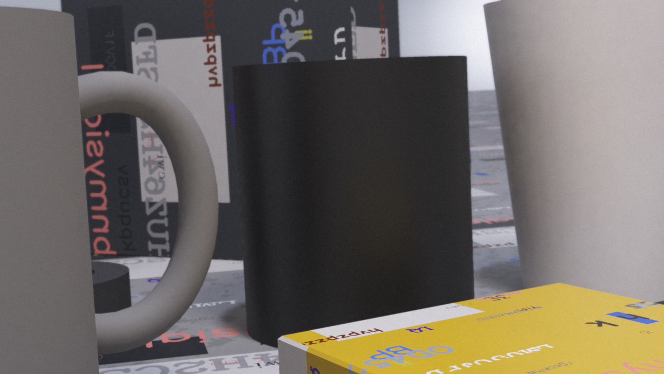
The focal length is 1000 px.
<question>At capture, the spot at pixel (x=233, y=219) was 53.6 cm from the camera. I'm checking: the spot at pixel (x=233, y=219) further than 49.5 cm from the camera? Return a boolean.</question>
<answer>True</answer>
